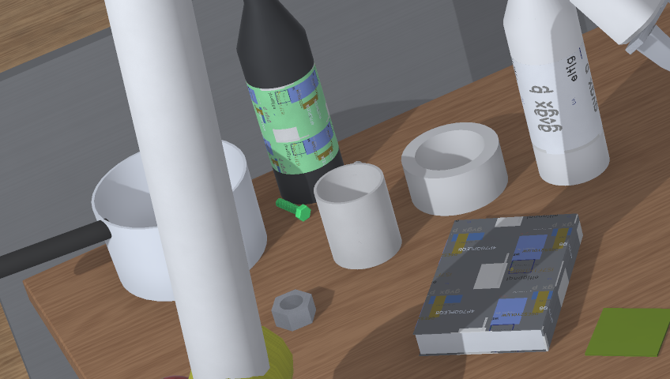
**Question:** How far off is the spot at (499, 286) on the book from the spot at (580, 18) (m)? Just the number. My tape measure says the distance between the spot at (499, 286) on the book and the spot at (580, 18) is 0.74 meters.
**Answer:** 0.74

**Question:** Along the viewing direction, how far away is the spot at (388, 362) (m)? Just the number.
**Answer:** 2.54

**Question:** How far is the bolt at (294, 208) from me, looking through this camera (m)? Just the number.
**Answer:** 2.79

